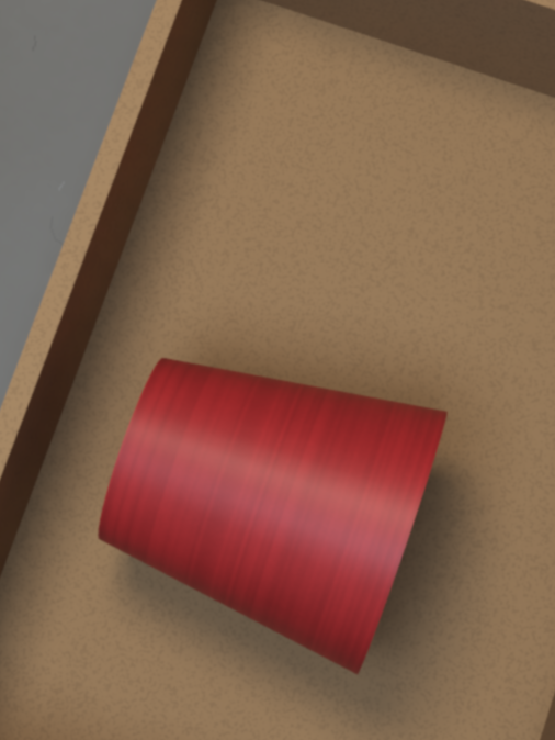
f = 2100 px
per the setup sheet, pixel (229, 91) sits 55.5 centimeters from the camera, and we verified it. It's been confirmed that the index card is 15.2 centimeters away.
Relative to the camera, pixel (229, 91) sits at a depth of 55.5 centimeters.
